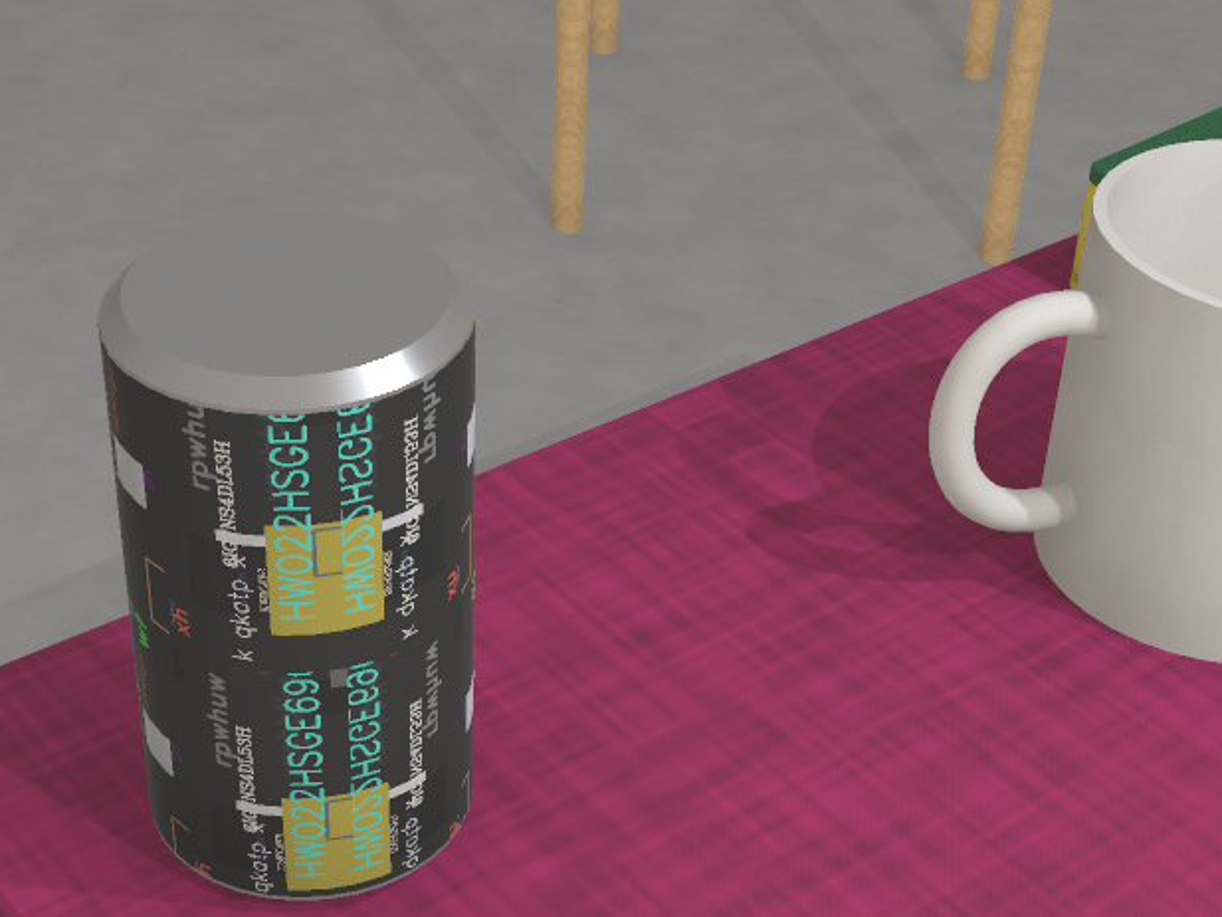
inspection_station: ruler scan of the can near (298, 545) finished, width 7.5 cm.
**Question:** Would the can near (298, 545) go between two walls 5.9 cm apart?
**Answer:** no

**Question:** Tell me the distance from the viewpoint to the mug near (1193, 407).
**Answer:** 58 cm

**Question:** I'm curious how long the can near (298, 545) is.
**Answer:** 15.6 cm

